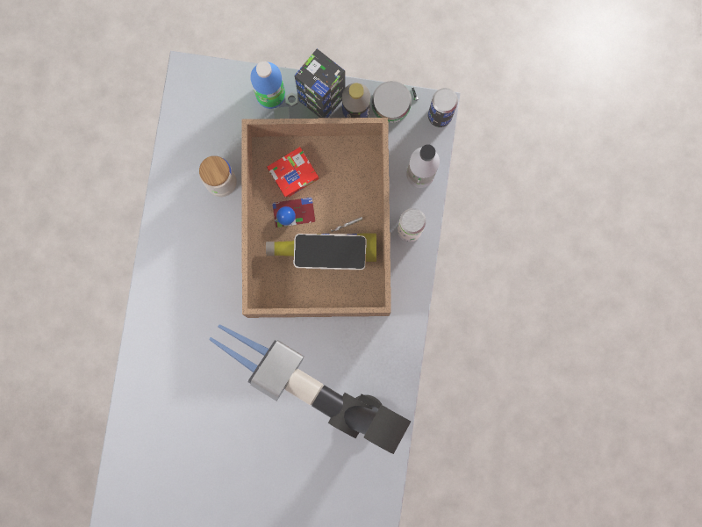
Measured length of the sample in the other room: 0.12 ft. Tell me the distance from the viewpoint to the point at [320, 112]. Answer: Roughly 7.8 ft
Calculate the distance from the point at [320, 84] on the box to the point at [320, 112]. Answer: Roughly 0.5 ft
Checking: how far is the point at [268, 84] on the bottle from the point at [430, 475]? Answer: Roughly 4.7 ft
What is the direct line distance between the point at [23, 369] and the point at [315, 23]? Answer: Roughly 4.4 ft
